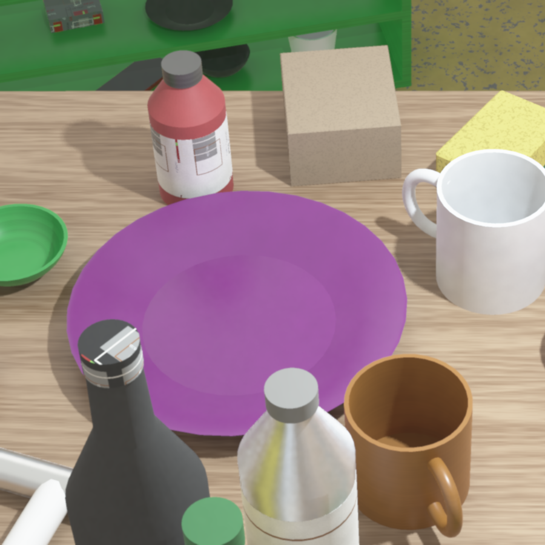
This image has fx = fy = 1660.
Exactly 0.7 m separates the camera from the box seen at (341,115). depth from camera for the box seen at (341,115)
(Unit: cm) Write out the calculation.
Depth = 70.0 cm (your figure)
Answer: 70.0 cm
